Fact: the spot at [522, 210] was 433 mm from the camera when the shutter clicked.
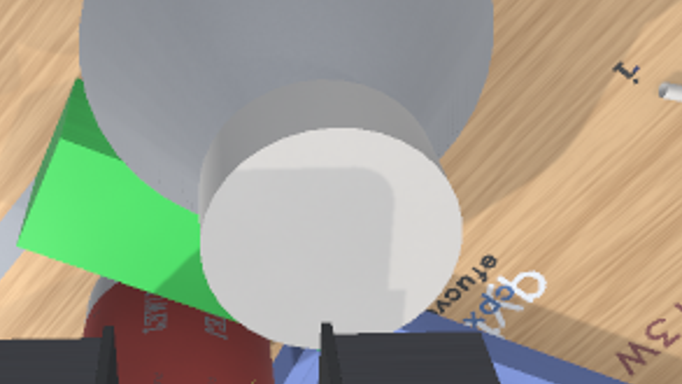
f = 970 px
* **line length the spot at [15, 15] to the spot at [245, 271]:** 256 mm
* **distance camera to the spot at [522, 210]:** 433 mm
